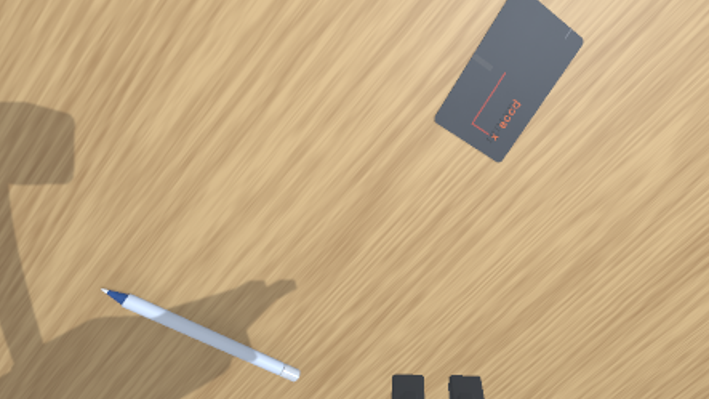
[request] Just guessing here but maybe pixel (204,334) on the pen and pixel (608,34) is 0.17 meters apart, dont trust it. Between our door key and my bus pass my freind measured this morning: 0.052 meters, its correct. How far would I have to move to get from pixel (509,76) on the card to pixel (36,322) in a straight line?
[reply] 0.341 meters or so.
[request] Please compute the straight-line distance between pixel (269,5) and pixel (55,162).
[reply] Looks like 0.15 meters.
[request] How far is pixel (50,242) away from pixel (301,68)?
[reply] Estimated: 0.186 meters.
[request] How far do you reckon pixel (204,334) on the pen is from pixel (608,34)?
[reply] Around 0.321 meters.
